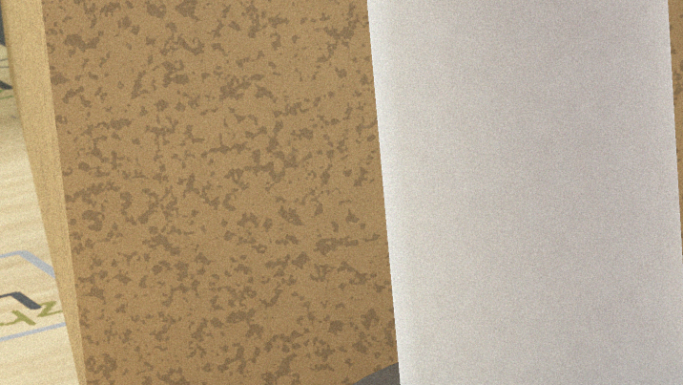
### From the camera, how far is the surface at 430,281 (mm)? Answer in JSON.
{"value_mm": 587}

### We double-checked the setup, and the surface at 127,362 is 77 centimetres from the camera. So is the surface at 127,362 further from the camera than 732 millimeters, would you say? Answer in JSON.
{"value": true}

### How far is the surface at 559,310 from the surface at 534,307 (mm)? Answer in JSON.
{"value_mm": 5}

